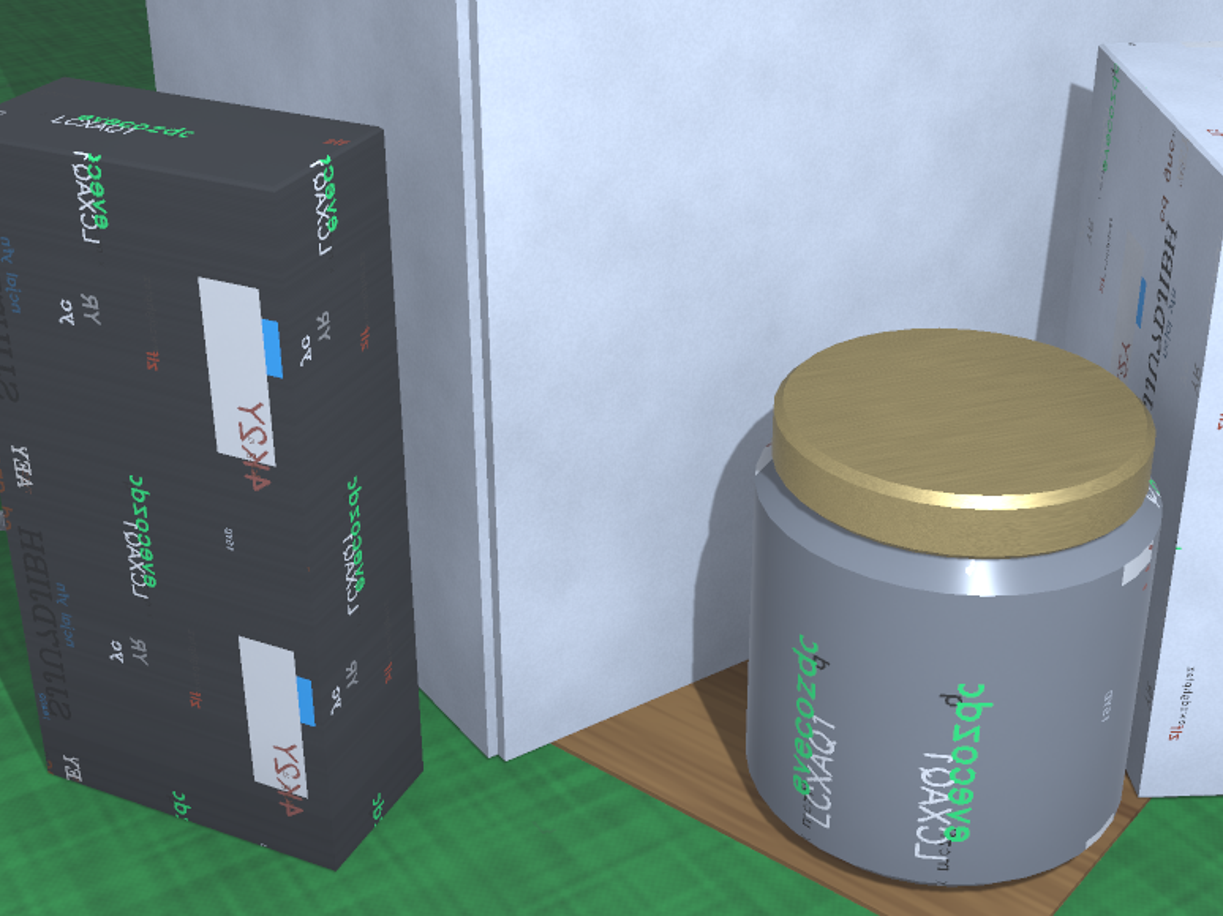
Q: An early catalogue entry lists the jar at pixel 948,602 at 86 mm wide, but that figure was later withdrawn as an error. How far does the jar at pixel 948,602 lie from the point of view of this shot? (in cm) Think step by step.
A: Actual span ≈ 8.5 cm
Endpoints: (751, 589), (1146, 625)
Span in pixels = √((1146 − 751)² + (625 − 589)²) = 397 px
Focal length ≈ 1850 px
Distance from the camera = focal length × actual span / span in pixels = 1850 × 8.5 / 397 = 39.6 cm
